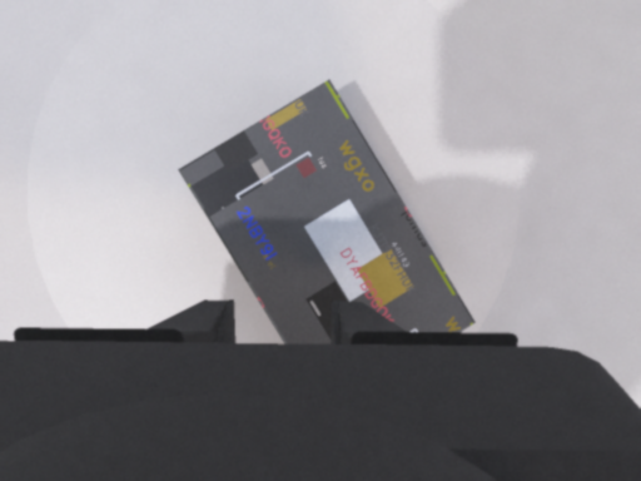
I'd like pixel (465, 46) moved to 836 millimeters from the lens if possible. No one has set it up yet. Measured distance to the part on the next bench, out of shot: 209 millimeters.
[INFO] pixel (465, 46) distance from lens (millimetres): 180
